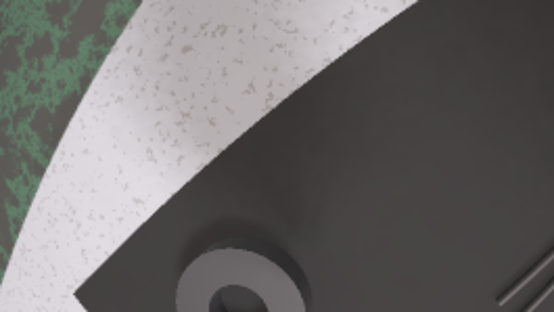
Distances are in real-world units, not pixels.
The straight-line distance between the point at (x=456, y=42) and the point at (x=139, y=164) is 17.1 cm.
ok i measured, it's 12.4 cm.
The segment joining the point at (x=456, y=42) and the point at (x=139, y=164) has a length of 12.4 cm.
